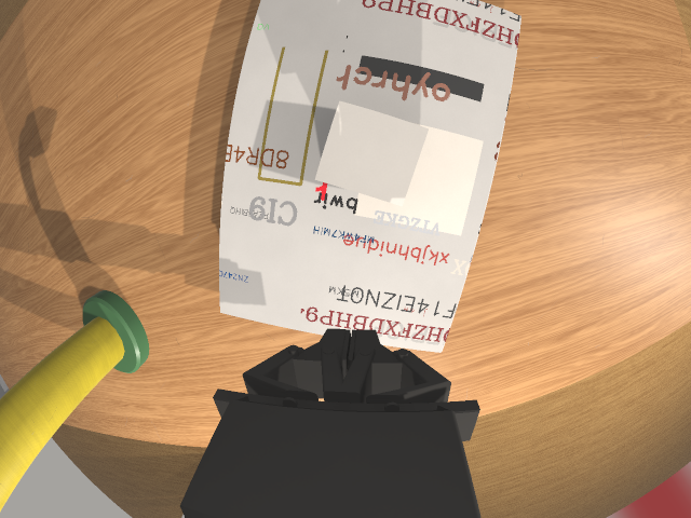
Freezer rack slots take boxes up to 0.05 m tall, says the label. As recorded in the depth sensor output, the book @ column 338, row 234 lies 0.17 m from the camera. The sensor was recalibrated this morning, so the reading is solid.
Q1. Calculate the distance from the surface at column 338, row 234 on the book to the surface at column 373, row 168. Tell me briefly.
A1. 0.05 m

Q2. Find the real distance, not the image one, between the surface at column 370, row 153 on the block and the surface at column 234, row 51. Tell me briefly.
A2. Straight line: 0.14 m.

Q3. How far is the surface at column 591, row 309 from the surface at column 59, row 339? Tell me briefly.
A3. I get 0.62 m.

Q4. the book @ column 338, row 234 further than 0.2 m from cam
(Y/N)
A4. N.

